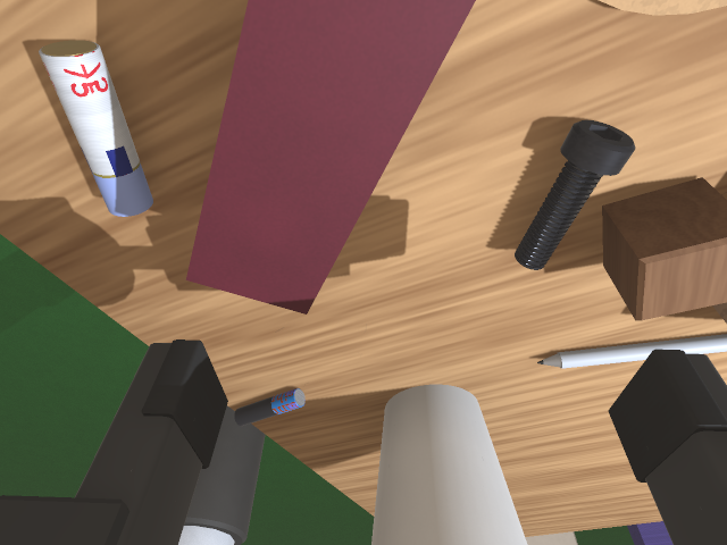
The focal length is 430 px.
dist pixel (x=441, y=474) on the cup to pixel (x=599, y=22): 18.1 centimetres
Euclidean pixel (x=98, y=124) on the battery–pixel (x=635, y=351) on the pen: 23.6 centimetres
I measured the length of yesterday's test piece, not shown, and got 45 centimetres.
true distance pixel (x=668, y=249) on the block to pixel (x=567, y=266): 4.6 centimetres
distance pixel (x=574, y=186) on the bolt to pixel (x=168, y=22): 12.6 centimetres
